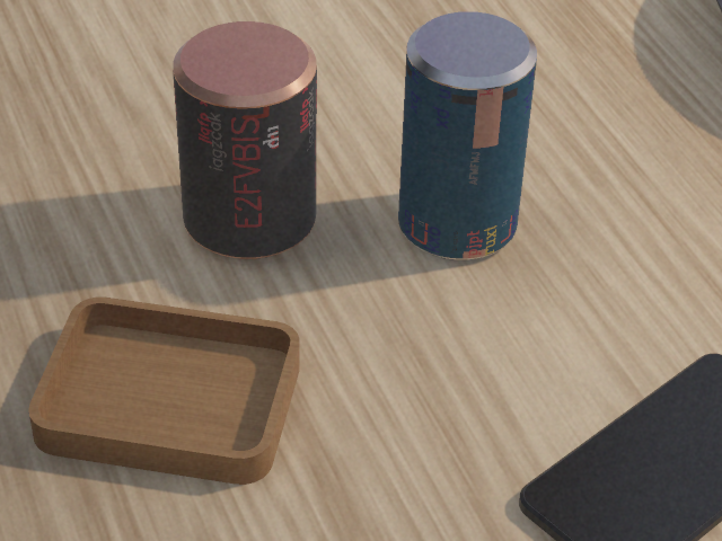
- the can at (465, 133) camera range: 82 cm
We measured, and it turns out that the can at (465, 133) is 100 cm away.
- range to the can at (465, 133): 100 cm
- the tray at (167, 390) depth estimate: 98 cm
